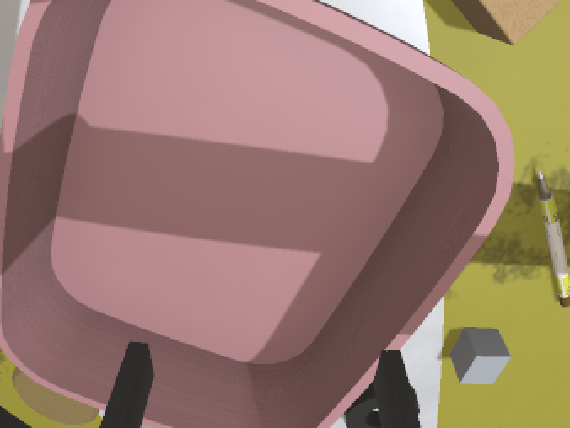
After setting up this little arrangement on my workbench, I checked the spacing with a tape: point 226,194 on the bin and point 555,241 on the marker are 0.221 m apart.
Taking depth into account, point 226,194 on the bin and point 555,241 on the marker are 0.221 m apart.
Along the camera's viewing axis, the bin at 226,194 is 0.262 m out.
